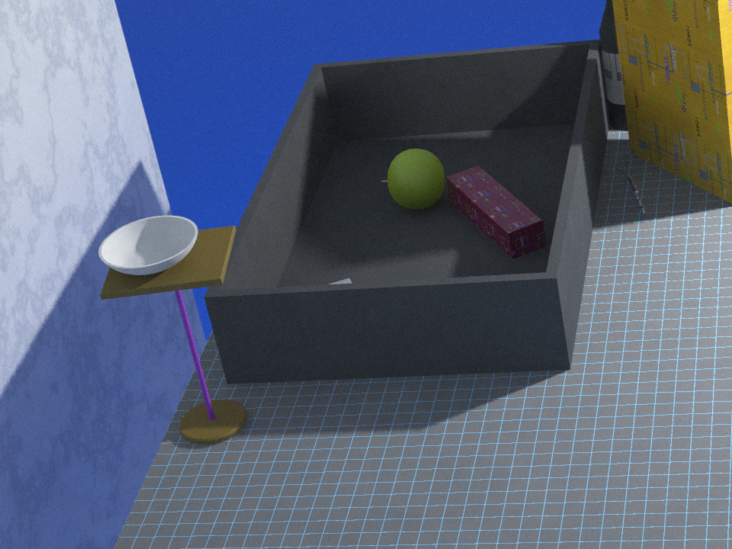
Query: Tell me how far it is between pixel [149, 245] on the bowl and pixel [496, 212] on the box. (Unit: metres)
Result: 0.5 metres
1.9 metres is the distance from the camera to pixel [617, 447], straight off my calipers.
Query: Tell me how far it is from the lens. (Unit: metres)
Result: 1.9 metres
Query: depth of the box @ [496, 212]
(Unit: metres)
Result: 2.28 metres
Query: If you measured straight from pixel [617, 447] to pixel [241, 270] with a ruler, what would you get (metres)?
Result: 0.52 metres
